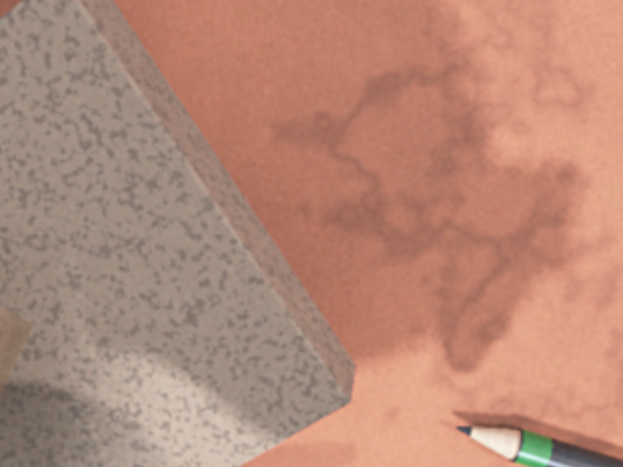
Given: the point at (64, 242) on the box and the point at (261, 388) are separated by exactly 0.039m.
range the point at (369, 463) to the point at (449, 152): 0.063m
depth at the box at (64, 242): 0.115m
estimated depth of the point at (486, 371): 0.13m
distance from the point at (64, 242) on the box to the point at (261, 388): 0.039m
